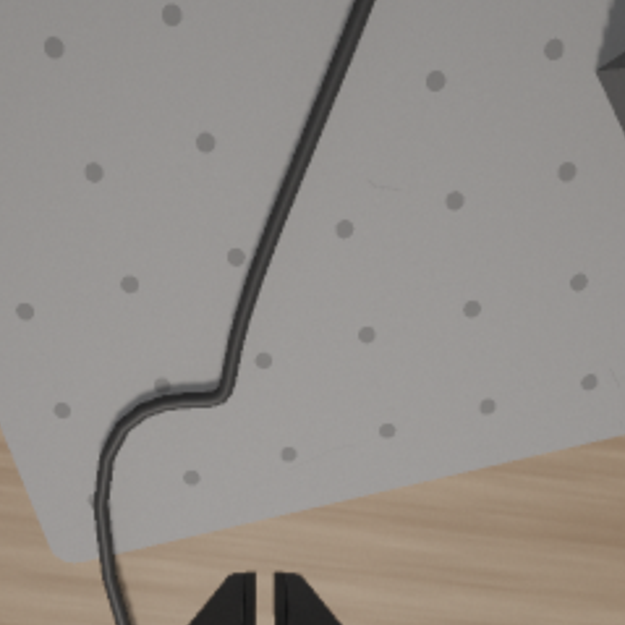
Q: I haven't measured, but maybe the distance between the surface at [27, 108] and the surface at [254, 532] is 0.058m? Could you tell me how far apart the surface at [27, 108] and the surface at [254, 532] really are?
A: 0.168m.
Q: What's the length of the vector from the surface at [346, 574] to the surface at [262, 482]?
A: 0.054m.
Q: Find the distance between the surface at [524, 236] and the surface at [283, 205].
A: 0.082m.
